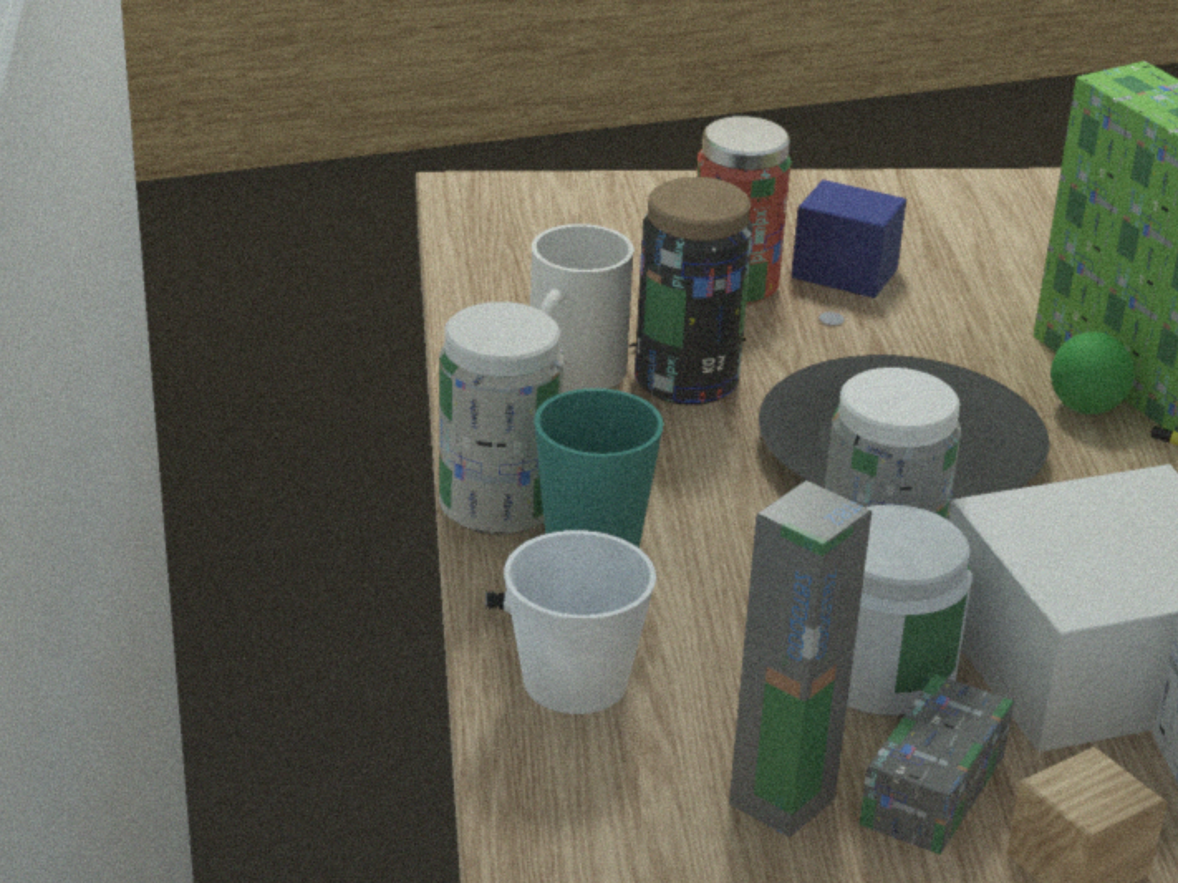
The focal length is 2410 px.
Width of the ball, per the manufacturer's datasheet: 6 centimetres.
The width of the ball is 6 centimetres.
